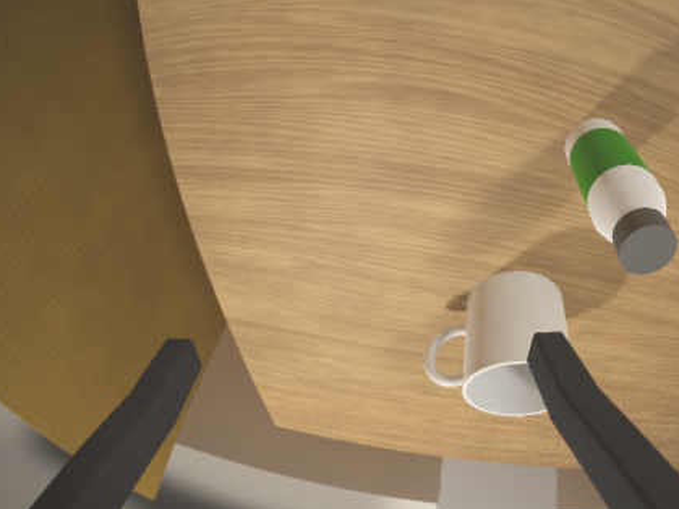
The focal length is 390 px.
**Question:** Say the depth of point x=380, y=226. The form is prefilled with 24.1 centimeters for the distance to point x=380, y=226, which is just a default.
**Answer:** 30 centimeters

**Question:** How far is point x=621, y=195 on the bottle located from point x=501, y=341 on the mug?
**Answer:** 14.1 centimeters

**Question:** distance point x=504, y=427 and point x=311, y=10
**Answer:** 54.8 centimeters

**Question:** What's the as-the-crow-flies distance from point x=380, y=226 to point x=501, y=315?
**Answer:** 11.5 centimeters

